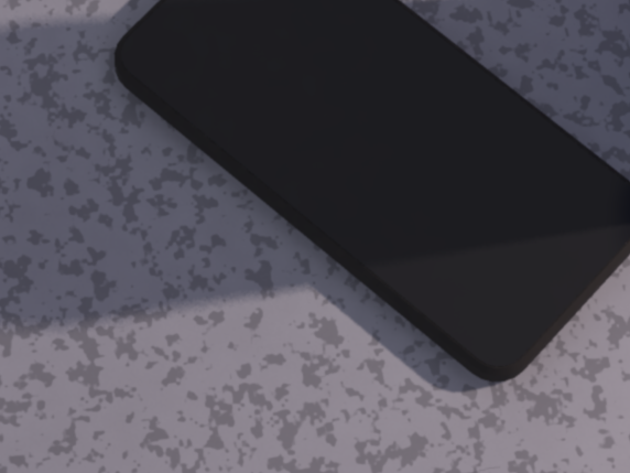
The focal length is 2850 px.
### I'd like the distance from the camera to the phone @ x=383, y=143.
79.1cm.

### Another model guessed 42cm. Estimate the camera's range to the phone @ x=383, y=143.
79.1cm or so.

